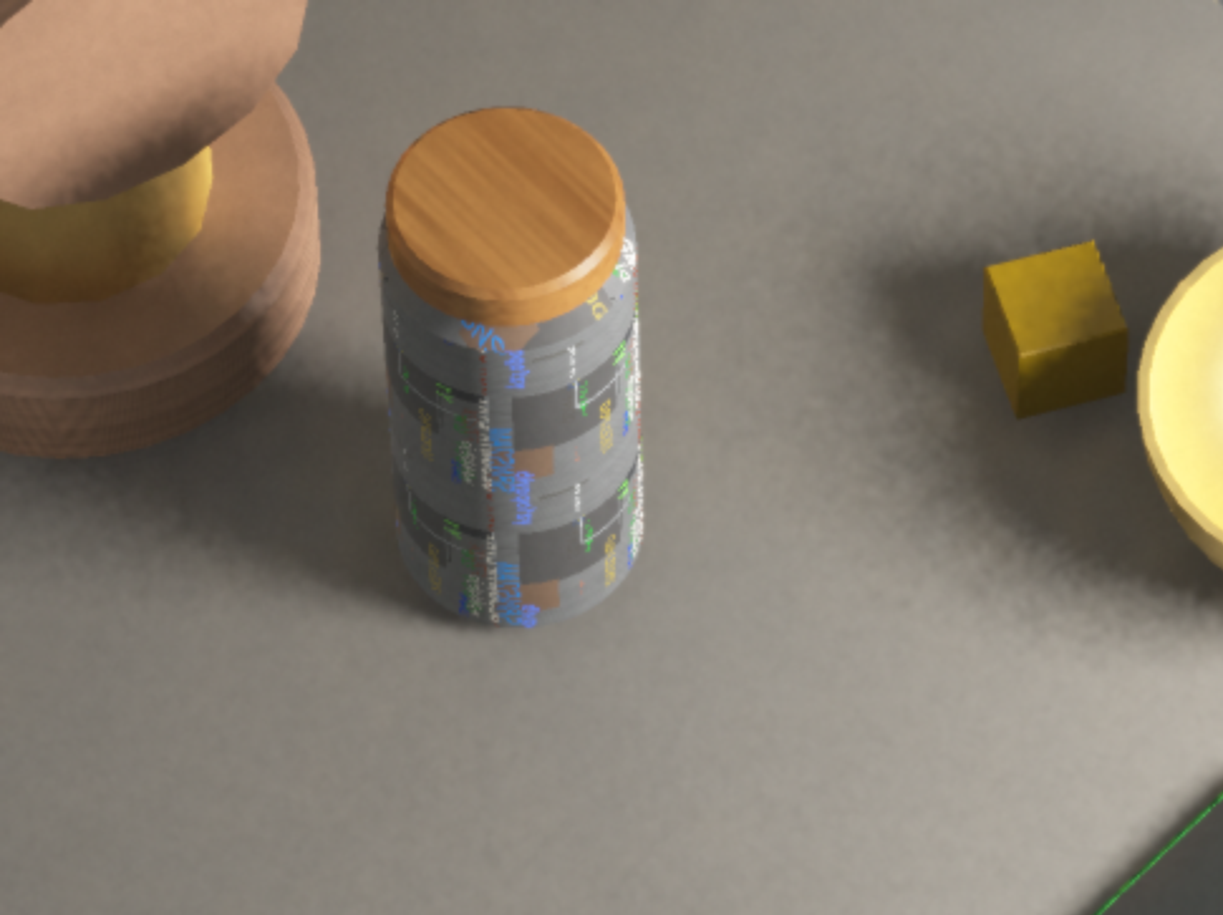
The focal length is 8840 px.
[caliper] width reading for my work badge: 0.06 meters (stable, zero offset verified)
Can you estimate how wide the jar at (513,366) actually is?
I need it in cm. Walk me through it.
Depth ≈ 220.4 cm
Edge pixels: (386, 370), (639, 363)
Apparent size = √((639 - 386)² + (370 - 363)²) = 253 px
True size = depth × apparent size / focal length = 220.4 × 253 / 8840 = 6.3 cm
